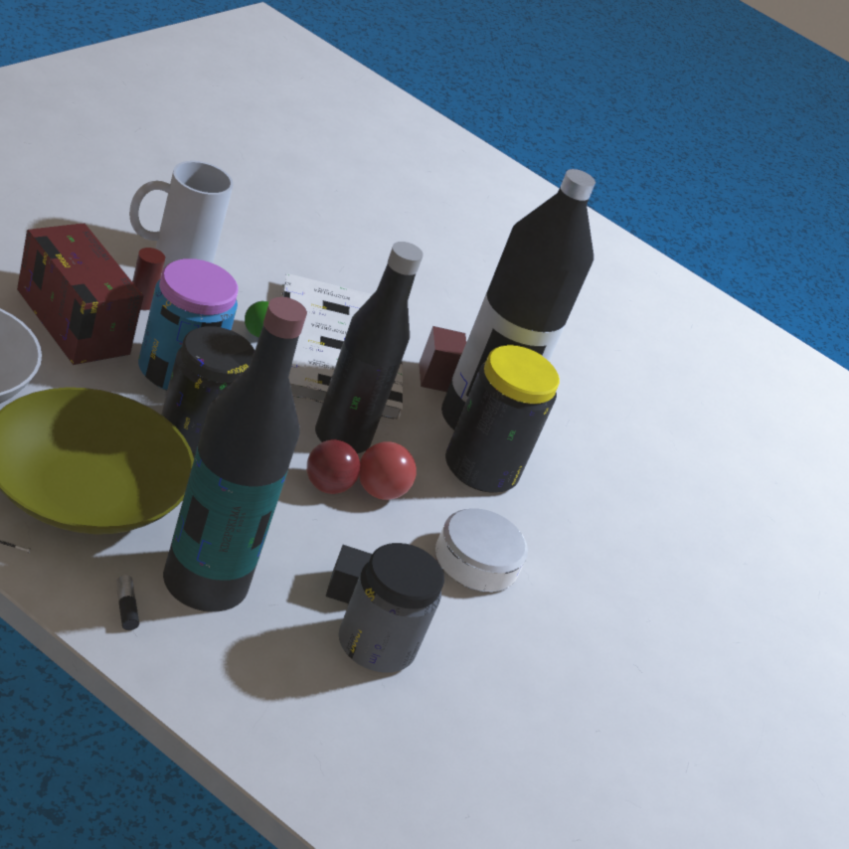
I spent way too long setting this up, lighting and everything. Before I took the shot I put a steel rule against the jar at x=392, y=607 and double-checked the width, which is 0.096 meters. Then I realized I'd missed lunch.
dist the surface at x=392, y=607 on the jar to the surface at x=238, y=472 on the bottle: 0.241 meters
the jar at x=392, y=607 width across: 0.096 meters
